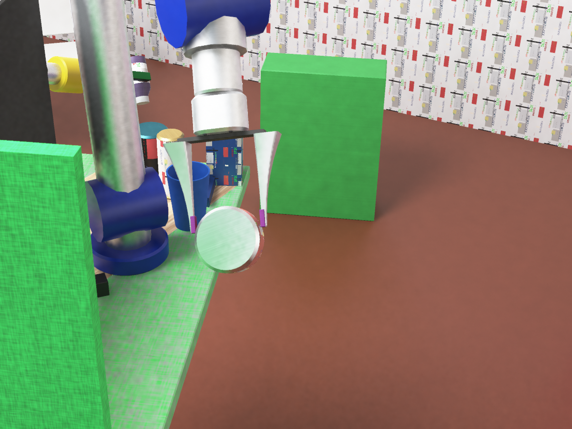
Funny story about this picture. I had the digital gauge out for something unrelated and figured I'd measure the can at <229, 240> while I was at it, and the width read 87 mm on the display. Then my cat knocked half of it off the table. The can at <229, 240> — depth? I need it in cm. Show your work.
True size = 8.7 cm, as given
Edge pixels: (194, 239), (264, 239)
Size in the image = 264 - 194 = 70 px
Focal length ≈ 880 px
Depth = focal length * true size / size in the image = 880 * 8.7 / 70 = 109.4 cm
